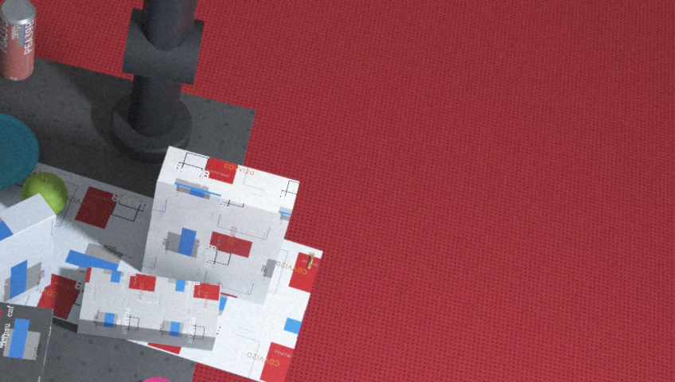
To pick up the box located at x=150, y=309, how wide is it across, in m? 0.09 m
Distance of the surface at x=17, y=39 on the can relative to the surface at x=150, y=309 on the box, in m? 0.46 m
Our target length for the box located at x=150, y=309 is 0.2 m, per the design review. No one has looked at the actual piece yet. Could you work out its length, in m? 0.18 m
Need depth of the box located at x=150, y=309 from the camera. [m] 1.97 m
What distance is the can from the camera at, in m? 2.12 m
